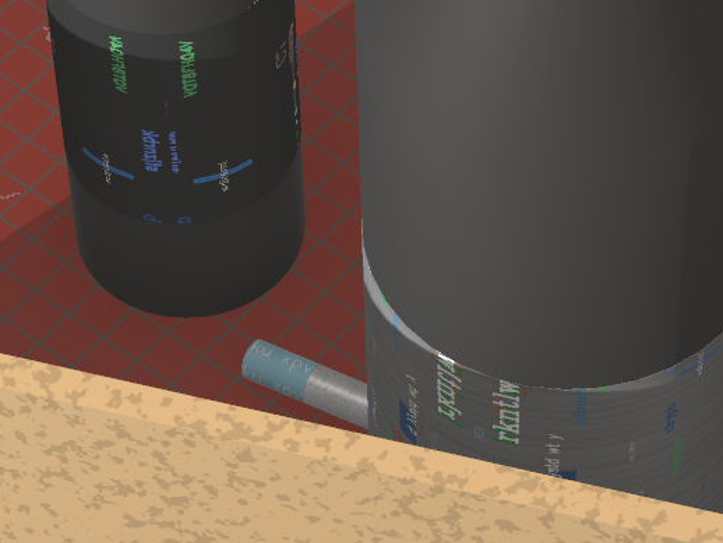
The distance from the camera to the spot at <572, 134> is 82.3 cm.
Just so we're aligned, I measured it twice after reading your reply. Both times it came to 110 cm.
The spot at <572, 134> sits 110 cm from the camera.
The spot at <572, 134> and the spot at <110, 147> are 32.1 cm apart.
